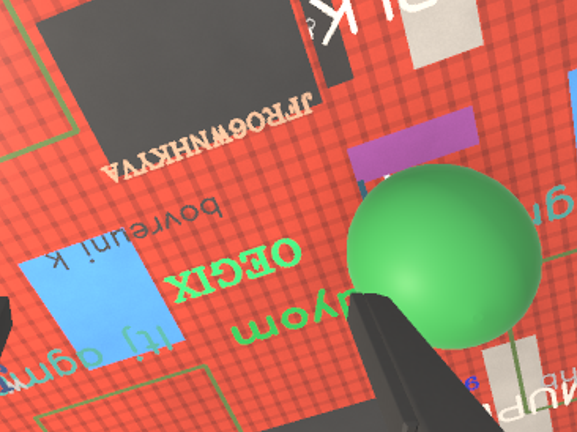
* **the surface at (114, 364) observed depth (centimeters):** 29.2
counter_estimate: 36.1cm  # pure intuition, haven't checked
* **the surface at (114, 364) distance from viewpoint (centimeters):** 29.2
